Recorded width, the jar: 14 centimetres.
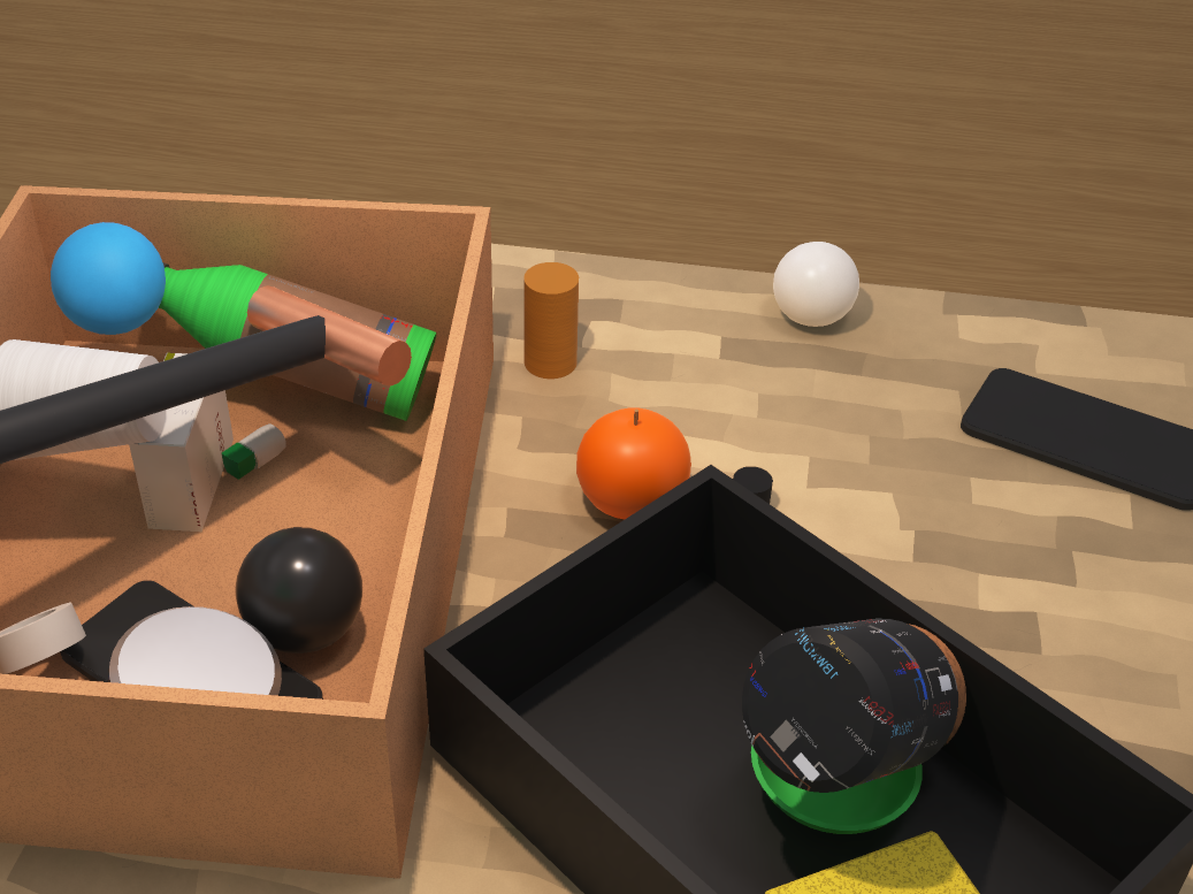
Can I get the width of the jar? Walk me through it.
Actual size = 14.0 cm (your figure)
There's nothing to calculate: the width is 14.0 cm.
